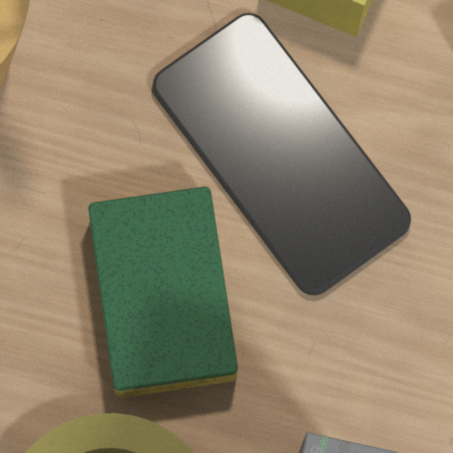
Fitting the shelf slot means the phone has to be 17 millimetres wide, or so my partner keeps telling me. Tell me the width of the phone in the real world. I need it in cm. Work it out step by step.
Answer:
Distance from the camera ≈ 122.1 cm
Edges: (227, 193), (334, 113)
Apparent size = √((334 - 227)² + (193 - 113)²) = 134 px
Focal length ≈ 2320 px
Actual size = distance from the camera · apparent size / focal length = 122.1 · 134 / 2320 = 7.1 cm
